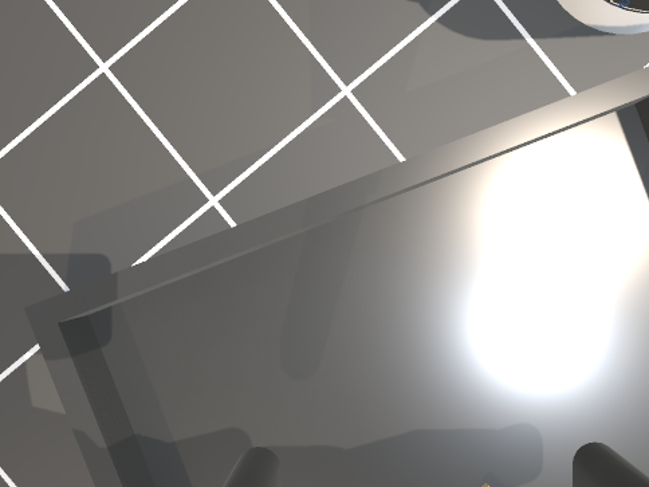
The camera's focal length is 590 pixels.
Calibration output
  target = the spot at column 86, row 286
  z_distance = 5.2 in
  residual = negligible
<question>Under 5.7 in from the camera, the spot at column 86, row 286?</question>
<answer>yes</answer>
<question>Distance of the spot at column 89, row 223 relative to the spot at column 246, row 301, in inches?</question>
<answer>1.7 in</answer>
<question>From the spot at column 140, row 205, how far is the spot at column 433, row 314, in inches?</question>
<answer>3.1 in</answer>
